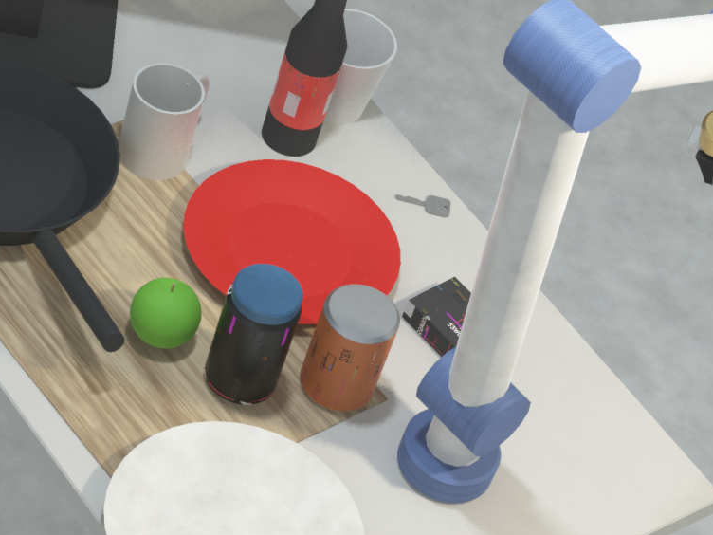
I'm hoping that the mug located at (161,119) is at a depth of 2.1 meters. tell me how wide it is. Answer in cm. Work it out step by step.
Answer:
Distance from the camera ≈ 250.9 cm
Opposite edges: (126, 111), (194, 131)
Apparent size = sqrt((194 - 126)^2 + (131 - 111)^2) = 71 px
Focal length ≈ 2490 px
Real size = distance from the camera * apparent size / focal length = 250.9 * 71 / 2490 = 7.2 cm
